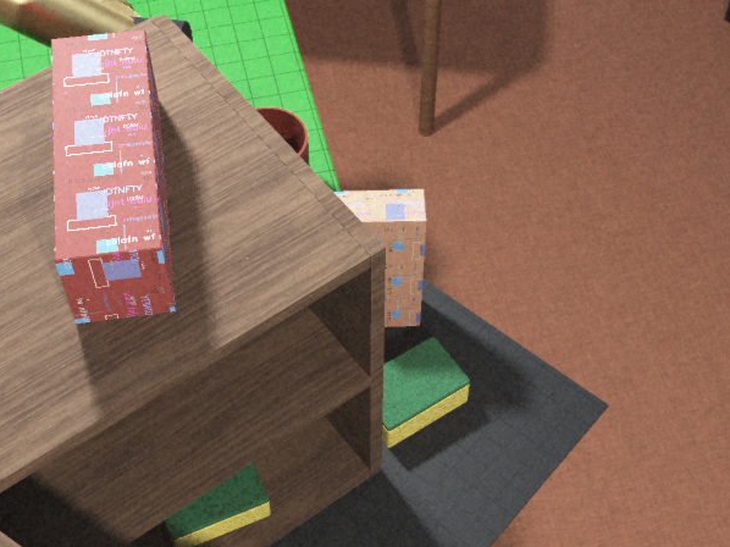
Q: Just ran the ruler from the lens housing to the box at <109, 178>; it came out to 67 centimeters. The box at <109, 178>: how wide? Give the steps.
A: Depth = 67.0 cm (from the question)
Edges: (53, 181), (164, 172)
Size in the image = √((164 - 53)² + (181 - 172)²) = 111 px
Focal length ≈ 1270 px
Real size = depth · size in the image / focal length = 67.0 · 111 / 1270 = 5.9 cm
